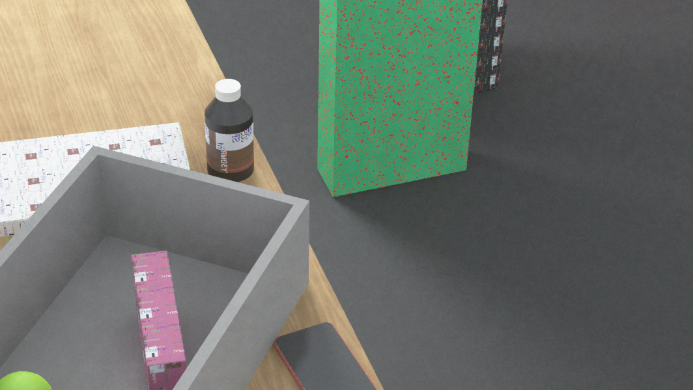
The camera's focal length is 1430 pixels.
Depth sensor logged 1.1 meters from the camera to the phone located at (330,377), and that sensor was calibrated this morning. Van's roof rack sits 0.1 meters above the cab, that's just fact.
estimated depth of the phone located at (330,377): 1.1 meters
